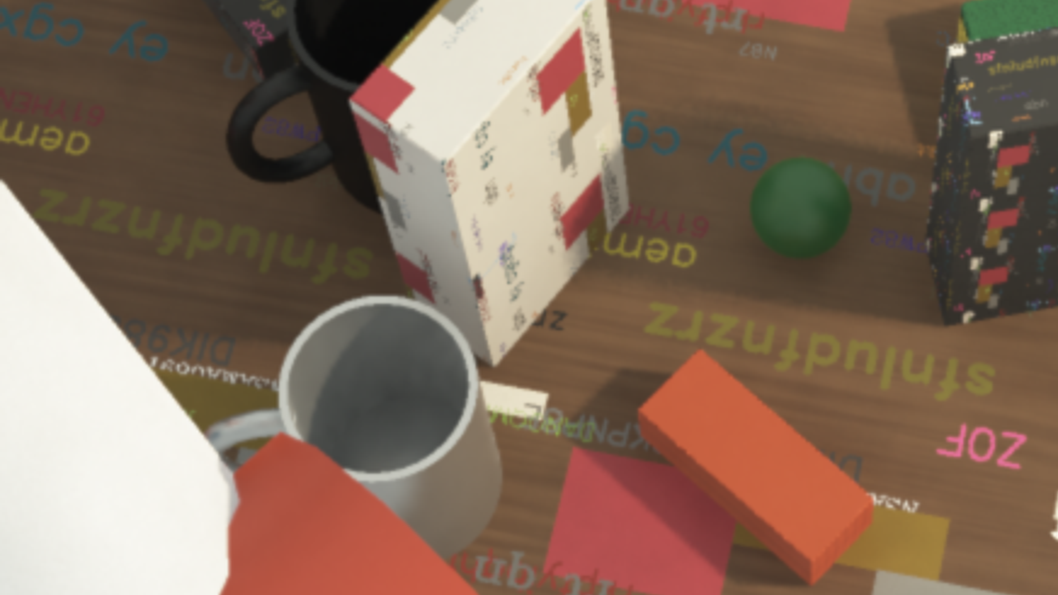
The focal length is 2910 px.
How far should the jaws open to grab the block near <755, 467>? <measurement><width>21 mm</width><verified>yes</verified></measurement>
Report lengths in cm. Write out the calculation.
True span = 2.1 cm, as given
So the width is 2.1 cm.
